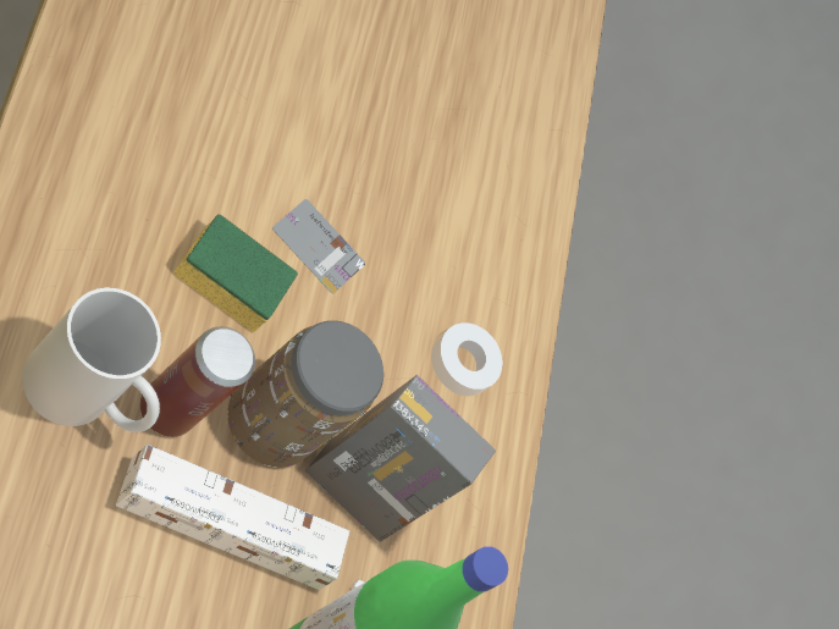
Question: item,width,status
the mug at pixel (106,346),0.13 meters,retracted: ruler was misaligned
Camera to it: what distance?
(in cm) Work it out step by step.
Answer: Actual size: about 11.0 cm
Opposite edges: (28, 358), (154, 360)
Size in pixels = sqrt((154 - 28)^2 + (360 - 358)^2) = 126 px
Focal length: about 1900 px
Distance = focal length * actual size / size in pixels = 1900 * 11.0 / 126 = 165.9 cm
